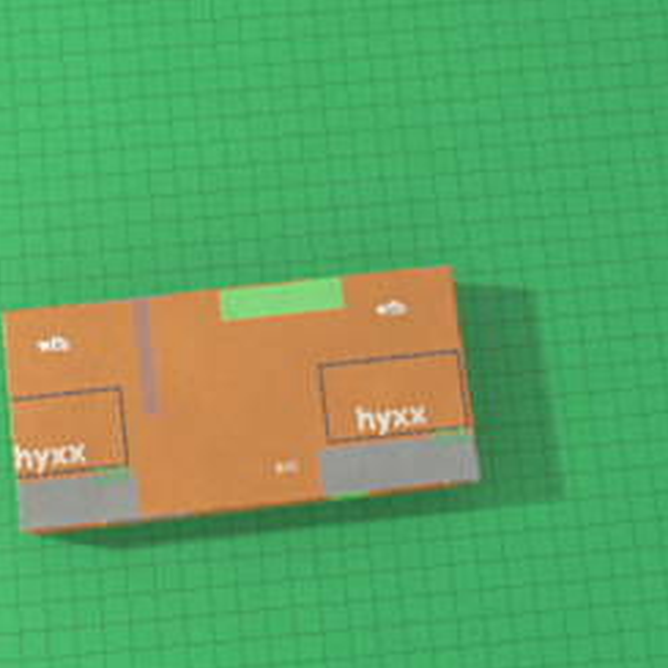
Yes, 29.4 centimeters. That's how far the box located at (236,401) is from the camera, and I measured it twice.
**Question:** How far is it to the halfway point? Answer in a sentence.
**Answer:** Going by the figure you gave, it's 14.7 centimeters.

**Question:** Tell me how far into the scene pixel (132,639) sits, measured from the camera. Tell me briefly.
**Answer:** 29.9 centimeters from the camera.

